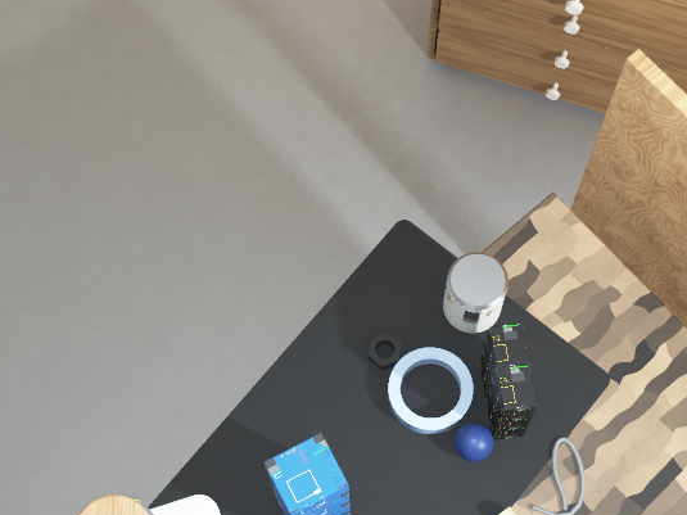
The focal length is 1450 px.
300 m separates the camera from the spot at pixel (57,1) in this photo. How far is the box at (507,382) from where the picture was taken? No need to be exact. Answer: About 1.7 m.
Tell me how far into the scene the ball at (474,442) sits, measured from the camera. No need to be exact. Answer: About 1.8 m.
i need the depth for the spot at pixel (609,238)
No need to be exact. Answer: About 2.1 m.
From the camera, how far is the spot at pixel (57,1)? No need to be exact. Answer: About 2.9 m, going by the photo. Is 300 m a typo?
